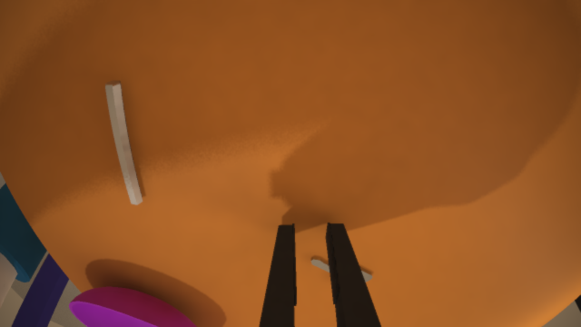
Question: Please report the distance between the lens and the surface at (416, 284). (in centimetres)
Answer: 17.3

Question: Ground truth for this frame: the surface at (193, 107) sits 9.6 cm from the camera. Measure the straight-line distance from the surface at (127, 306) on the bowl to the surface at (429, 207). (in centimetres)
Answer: 19.4

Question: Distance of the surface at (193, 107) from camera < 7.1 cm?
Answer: Nope

